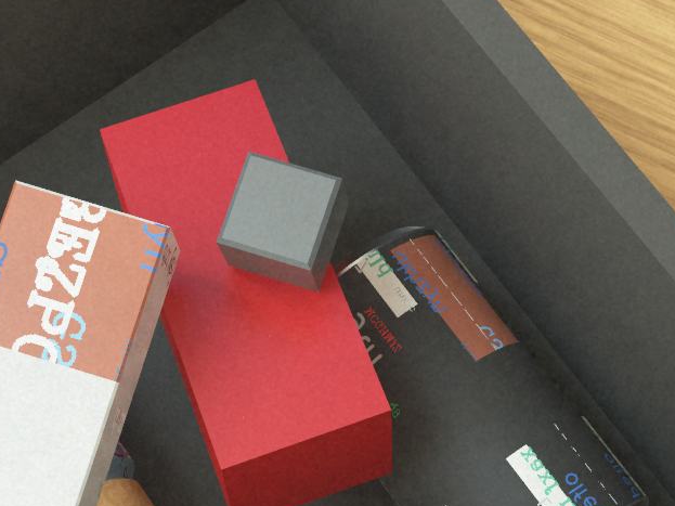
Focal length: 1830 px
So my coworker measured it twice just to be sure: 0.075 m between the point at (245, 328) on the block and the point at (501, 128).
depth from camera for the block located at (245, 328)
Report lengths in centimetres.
Depth: 42.4 cm.

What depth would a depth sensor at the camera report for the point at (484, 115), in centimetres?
That's 42.8 cm.

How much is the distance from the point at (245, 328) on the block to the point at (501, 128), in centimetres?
From what you told me, 7.5 cm.

